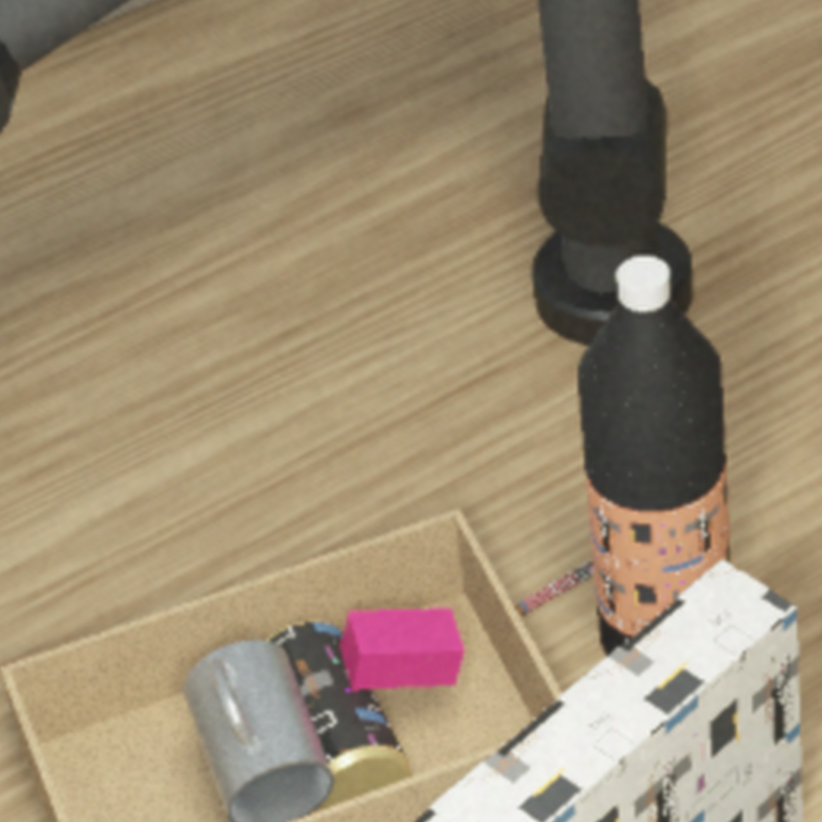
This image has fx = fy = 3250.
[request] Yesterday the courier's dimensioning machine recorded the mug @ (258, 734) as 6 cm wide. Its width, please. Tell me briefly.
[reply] In reality, the mug @ (258, 734) is 6 cm wide.
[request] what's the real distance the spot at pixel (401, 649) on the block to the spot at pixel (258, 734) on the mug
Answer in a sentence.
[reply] The distance from the spot at pixel (401, 649) on the block to the spot at pixel (258, 734) on the mug is 11 cm.
